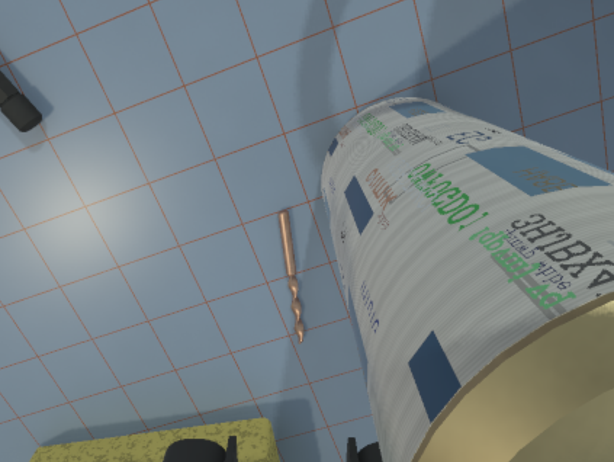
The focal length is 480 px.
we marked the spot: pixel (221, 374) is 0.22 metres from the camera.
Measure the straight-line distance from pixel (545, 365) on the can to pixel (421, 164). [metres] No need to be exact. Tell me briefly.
0.06 metres
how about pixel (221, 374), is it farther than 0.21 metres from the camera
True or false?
True
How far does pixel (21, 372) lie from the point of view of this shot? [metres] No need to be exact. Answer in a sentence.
That's 0.22 metres.
